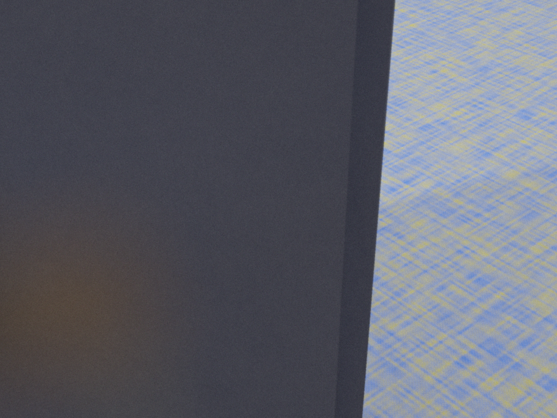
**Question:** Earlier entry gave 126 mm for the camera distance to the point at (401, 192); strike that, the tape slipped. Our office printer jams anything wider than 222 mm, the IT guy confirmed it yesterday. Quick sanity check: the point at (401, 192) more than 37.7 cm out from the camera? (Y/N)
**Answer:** Y

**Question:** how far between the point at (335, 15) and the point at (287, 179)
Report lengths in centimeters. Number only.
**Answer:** 3.4

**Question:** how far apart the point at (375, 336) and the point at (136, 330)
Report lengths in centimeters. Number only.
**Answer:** 52.5

